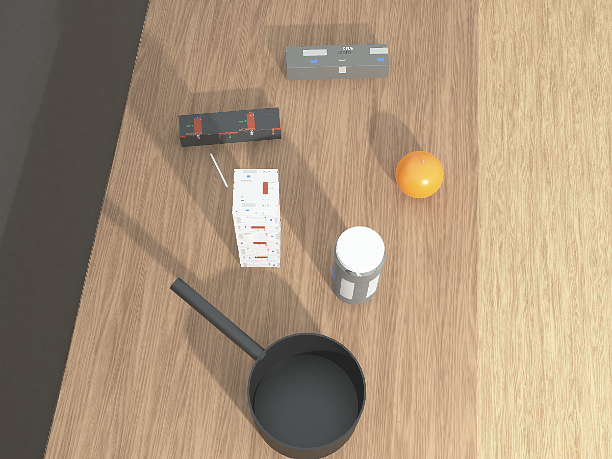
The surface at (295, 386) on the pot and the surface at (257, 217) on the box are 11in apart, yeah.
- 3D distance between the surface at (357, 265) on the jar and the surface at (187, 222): 14in.
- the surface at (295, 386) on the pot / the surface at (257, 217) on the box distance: 11in.
